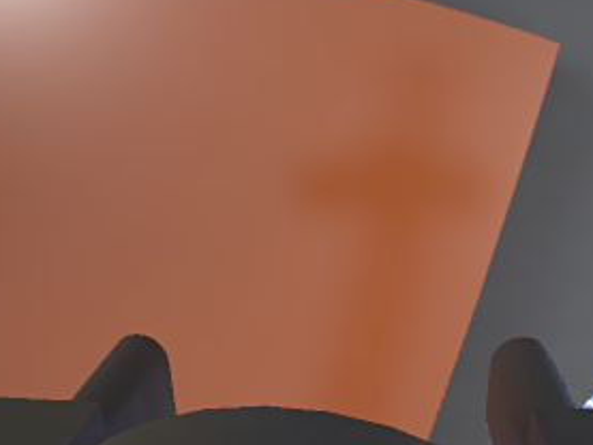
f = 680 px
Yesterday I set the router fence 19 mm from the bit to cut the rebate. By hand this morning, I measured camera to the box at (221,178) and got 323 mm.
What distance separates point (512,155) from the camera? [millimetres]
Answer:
296 mm
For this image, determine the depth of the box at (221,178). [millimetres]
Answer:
323 mm
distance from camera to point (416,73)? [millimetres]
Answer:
297 mm
